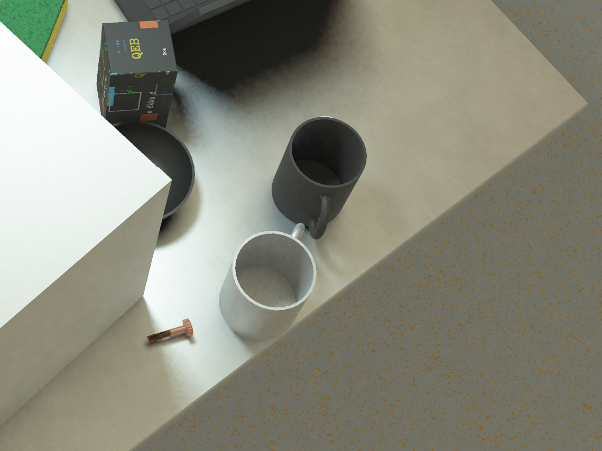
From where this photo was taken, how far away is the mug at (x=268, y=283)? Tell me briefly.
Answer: Roughly 133 cm.
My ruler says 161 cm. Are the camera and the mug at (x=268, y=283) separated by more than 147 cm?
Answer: yep
